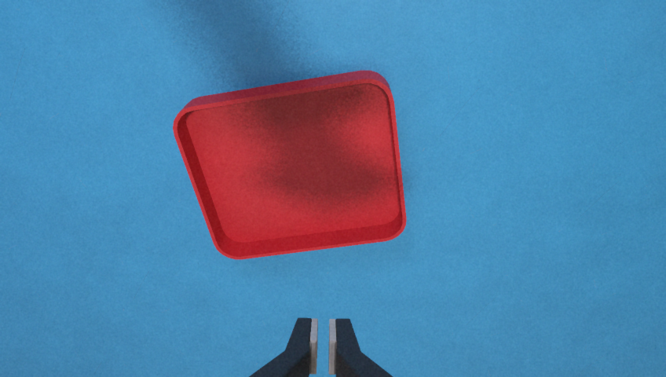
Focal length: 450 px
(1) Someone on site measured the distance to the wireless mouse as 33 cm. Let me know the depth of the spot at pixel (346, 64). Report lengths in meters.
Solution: Looks like 0.396 m.
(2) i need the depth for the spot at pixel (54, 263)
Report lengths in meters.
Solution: Depth: 0.511 m.
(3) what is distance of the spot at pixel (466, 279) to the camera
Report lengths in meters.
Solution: Around 0.513 m.
